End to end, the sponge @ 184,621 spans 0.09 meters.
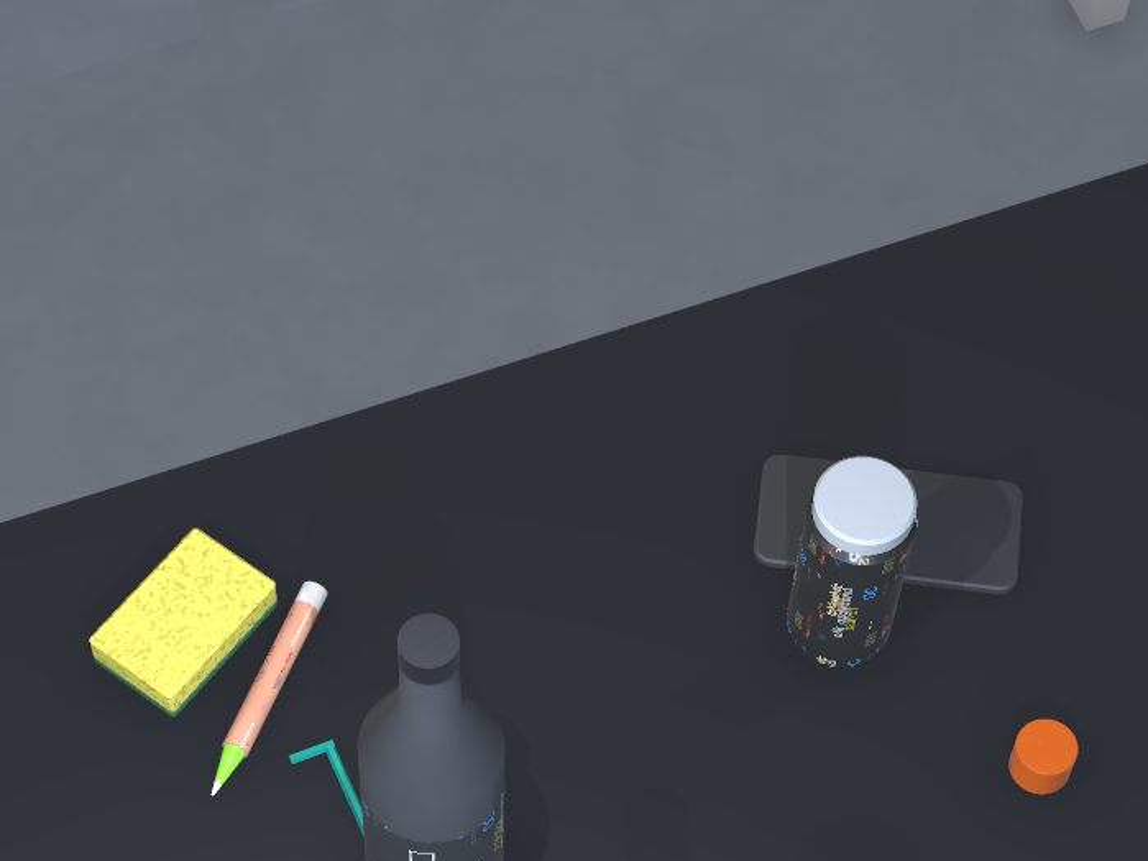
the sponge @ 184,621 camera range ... 1.6 meters.
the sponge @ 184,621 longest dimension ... 0.09 meters.
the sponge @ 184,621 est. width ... 0.06 meters.
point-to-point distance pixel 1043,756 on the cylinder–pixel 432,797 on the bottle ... 0.35 meters.
